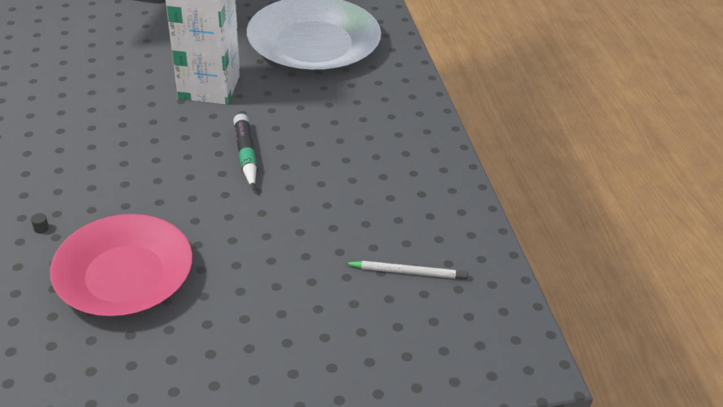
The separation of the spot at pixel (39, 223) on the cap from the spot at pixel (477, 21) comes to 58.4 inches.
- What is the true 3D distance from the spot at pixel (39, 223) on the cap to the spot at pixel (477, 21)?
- 58.4 inches.
